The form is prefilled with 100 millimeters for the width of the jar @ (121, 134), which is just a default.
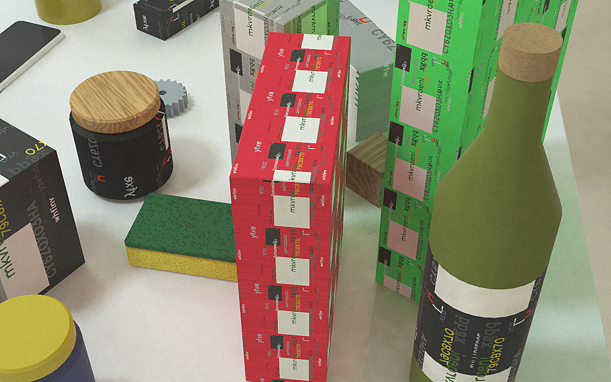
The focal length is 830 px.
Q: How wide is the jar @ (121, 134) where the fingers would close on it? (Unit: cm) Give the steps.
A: Depth ≈ 74.7 cm
Opposite edges: (75, 146), (167, 124)
Span in pixels = √((167 − 75)² + (146 − 124)²) = 95 px
Physical span = depth × span in pixels / focal length = 74.7 × 95 / 830 = 8.6 cm
